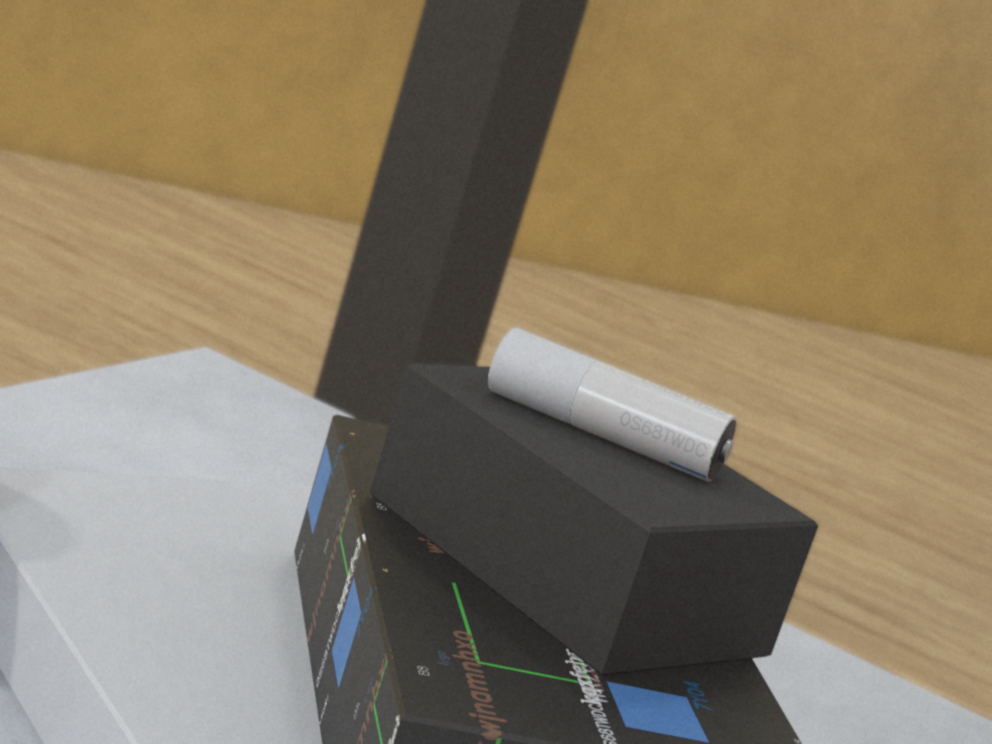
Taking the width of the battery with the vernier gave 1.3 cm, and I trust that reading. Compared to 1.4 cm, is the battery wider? No.
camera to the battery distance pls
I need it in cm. 37.9 cm.
